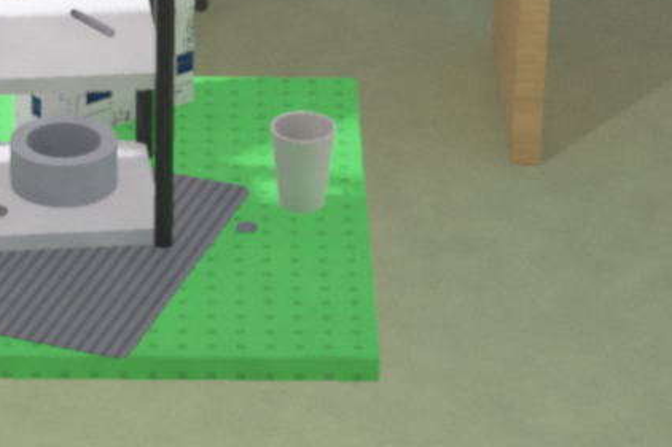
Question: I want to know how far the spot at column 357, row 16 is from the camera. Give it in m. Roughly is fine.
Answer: 5.8 m

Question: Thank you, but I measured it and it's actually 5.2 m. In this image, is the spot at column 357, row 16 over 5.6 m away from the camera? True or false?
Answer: False

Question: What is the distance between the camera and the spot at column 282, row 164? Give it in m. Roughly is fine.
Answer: 3.5 m

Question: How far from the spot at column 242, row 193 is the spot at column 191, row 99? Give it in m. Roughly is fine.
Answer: 0.2 m

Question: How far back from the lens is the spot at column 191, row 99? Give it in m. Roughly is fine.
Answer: 3.7 m

